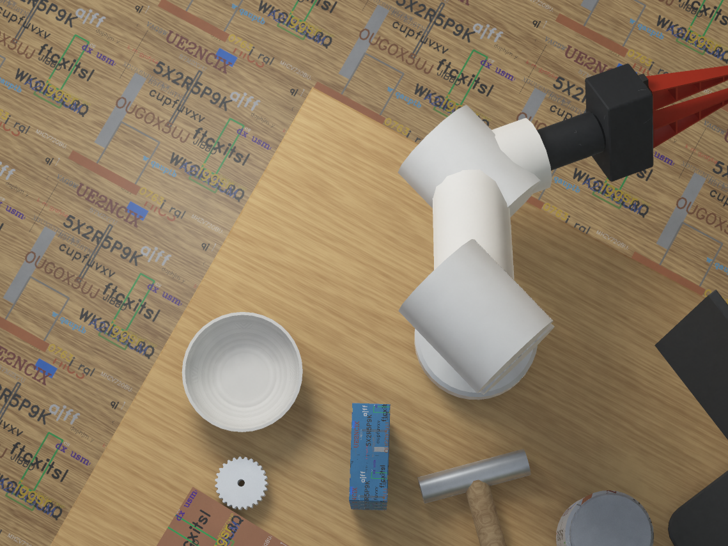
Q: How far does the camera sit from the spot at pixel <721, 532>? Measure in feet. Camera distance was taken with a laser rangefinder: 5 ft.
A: 5 ft
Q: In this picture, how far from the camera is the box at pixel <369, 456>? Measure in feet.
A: 5 ft
